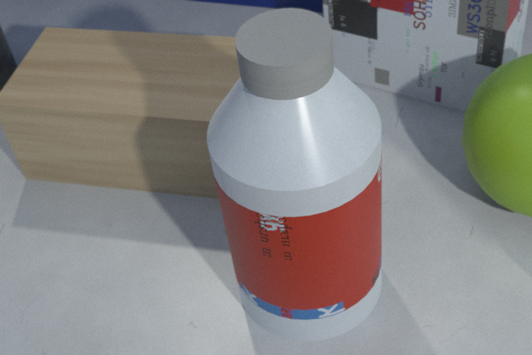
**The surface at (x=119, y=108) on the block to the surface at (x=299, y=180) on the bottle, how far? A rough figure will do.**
13 cm

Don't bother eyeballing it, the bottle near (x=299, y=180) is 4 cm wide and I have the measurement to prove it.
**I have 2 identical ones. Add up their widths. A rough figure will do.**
8 cm

